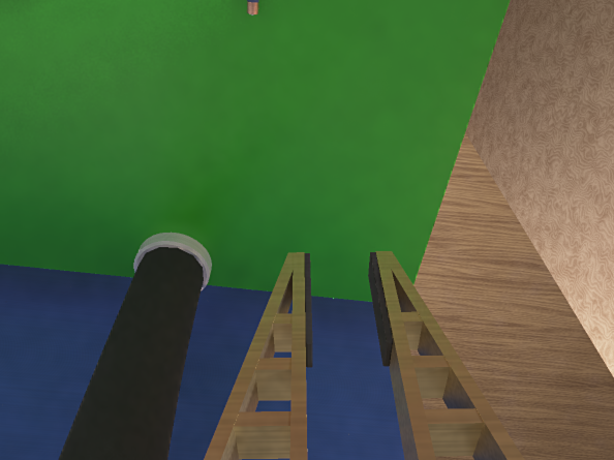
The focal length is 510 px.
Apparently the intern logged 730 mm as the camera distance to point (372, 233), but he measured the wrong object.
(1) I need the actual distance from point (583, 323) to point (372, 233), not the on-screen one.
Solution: It's about 338 mm.
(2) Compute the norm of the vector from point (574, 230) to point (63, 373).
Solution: I'd say 704 mm.
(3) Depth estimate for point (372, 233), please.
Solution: Roughly 594 mm from the viewpoint.
